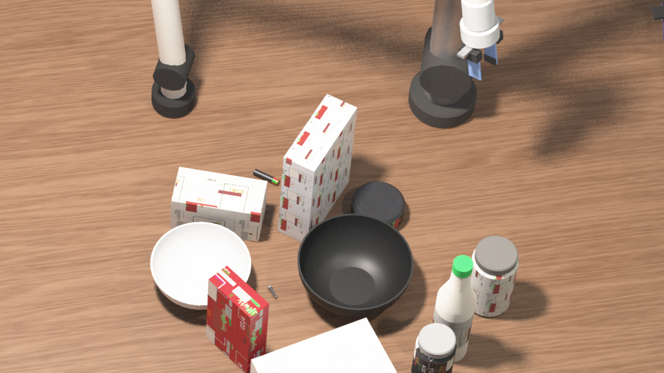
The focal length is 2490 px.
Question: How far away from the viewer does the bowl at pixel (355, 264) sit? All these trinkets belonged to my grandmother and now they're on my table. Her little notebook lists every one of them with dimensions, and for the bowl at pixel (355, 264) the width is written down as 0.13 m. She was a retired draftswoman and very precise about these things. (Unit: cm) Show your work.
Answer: Real size ≈ 13.0 cm, as given
Edge pixels: (298, 265), (413, 265)
Size in the image = 413 - 298 = 115 px
Distance from the camera = focal length · real size / size in the image = 2490 · 13.0 / 115 = 281.5 cm
